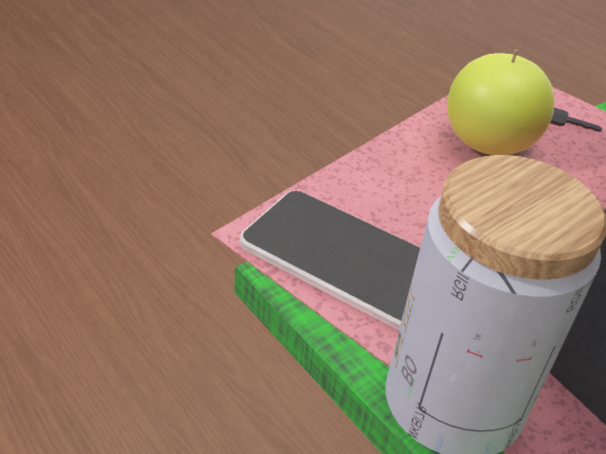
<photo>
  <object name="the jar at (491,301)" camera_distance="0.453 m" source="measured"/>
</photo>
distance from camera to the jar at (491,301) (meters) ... 0.453
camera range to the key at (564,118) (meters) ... 0.927
